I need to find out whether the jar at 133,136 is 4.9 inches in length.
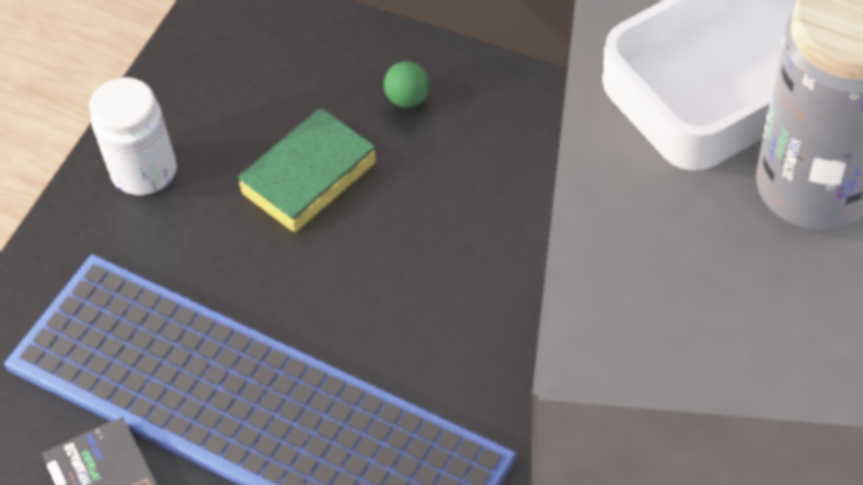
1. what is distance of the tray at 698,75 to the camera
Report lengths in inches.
42 inches
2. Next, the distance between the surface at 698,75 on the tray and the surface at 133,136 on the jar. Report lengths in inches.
23.7 inches
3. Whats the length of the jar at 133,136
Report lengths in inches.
4.2 inches
